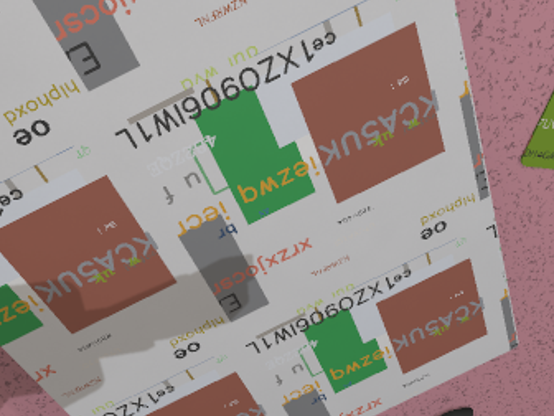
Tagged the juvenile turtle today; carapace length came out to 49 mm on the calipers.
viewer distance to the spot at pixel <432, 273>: 233 mm
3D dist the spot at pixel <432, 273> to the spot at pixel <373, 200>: 42 mm
